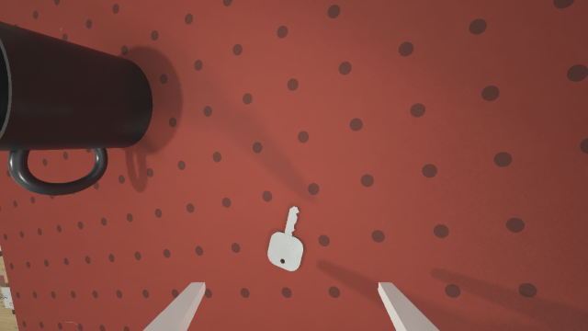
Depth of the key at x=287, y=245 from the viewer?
8.4 inches
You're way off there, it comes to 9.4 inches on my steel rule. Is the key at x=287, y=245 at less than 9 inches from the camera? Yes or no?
no
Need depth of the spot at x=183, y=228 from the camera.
11.2 inches
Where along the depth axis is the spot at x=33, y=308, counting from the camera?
15.6 inches
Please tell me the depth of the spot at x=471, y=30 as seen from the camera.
7.1 inches
